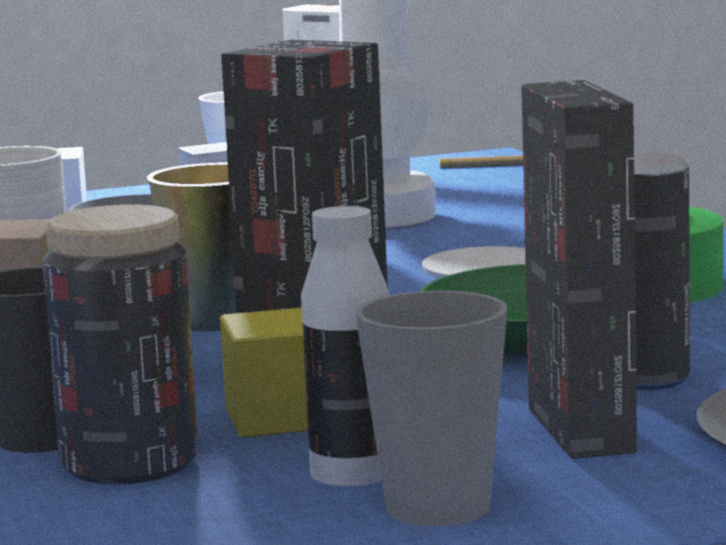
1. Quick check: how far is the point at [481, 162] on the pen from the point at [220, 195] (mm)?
613 mm
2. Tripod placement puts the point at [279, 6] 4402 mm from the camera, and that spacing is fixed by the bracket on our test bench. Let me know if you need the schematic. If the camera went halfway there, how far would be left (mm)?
2201 mm
